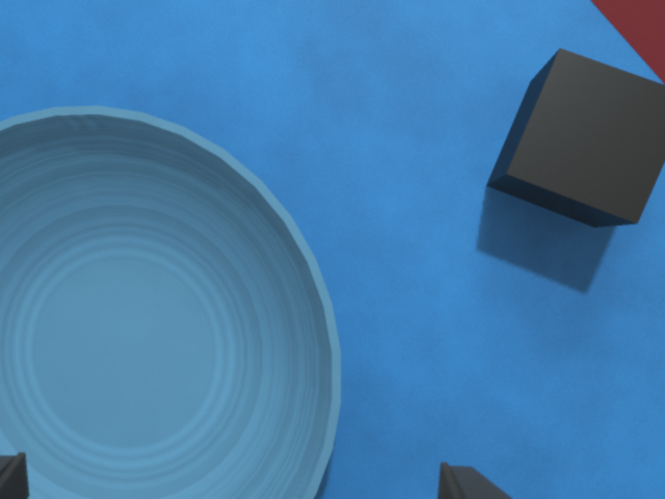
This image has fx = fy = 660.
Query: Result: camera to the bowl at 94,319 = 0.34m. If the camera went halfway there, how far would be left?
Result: It works out to 0.17m.
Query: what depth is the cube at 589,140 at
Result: 0.272m.
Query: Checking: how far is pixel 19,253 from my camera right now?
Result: The camera is 0.336m from pixel 19,253.
